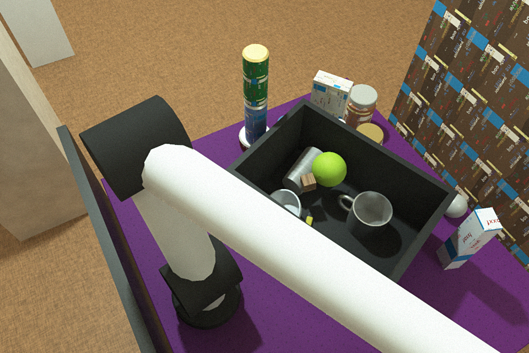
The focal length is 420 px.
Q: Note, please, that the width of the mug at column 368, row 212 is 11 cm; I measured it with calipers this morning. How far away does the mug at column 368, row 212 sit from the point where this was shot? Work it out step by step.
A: Real size = 11.0 cm (as stated)
Edges: (347, 219), (392, 213)
Size in the image = sqrt((392 - 347)^2 + (219 - 213)^2) = 45 px
Depth = focal length * real size / size in the image = 420 * 11.0 / 45 = 102.7 cm
